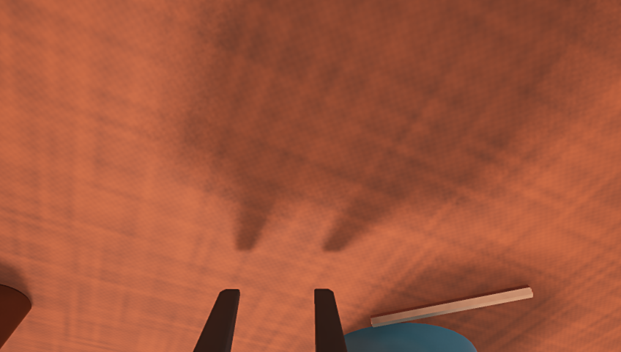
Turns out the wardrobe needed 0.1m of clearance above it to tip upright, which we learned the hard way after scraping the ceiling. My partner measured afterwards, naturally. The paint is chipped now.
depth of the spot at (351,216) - 0.108m
